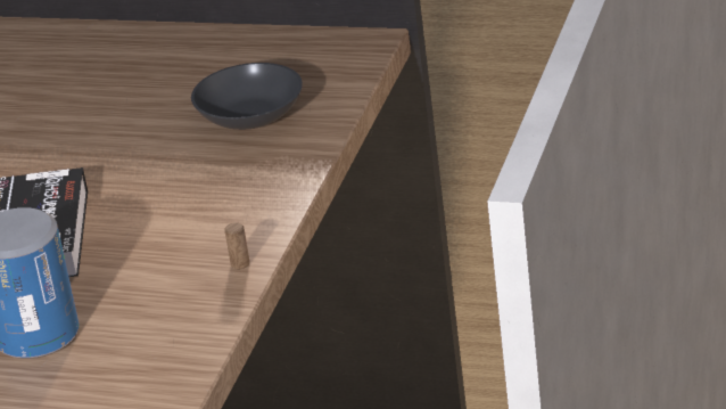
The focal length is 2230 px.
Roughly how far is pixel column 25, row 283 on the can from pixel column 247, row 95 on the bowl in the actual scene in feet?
1.5 feet.
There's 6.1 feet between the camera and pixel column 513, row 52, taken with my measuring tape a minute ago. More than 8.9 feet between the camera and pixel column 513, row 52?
No.
